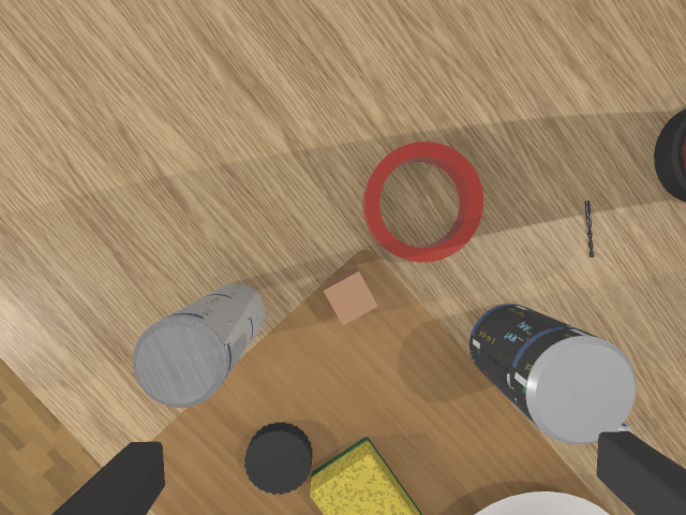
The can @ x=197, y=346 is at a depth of 209 mm.
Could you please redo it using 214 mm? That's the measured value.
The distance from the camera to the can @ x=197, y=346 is 214 mm.
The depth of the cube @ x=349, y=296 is 318 mm.
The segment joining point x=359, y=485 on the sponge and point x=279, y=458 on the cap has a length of 77 mm.
